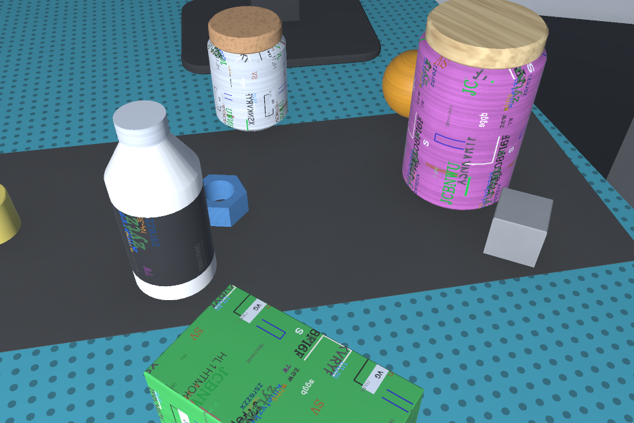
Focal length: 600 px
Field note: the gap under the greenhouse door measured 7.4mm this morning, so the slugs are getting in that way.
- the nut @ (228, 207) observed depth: 452mm
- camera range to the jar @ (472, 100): 405mm
